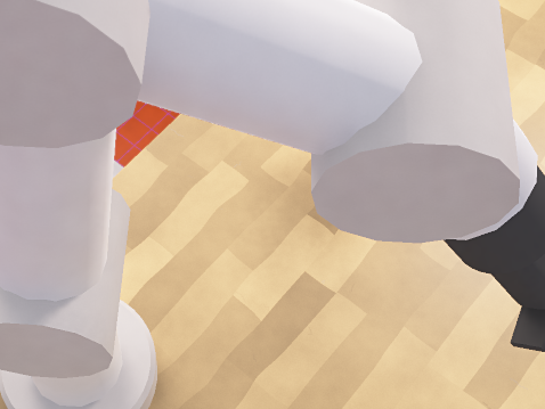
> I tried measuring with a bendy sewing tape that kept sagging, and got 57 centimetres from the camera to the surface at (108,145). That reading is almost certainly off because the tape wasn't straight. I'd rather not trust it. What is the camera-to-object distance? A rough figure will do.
Approximately 45 centimetres
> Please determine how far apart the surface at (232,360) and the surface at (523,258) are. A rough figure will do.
Approximately 33 centimetres
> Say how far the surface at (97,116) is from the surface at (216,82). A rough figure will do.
Approximately 5 centimetres
